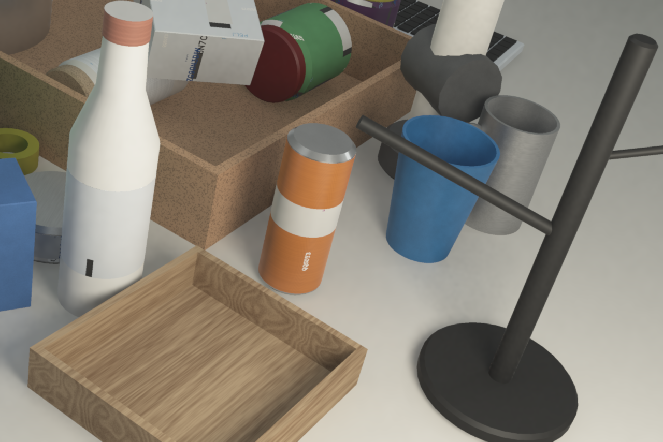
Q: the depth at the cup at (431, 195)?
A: 810 mm
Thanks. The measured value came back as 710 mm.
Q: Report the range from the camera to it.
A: 710 mm
